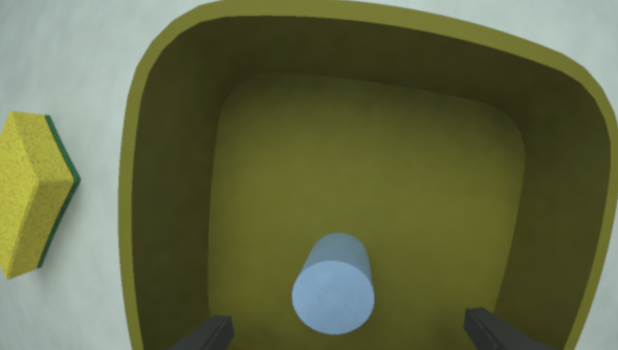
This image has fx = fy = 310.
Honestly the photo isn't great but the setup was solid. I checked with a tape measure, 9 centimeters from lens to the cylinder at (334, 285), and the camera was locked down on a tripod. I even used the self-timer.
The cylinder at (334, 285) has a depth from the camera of 9 centimeters.
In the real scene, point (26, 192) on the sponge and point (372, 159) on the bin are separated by 19 centimeters, point to point.
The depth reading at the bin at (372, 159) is 13 centimeters.
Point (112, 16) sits 15 centimeters from the camera.
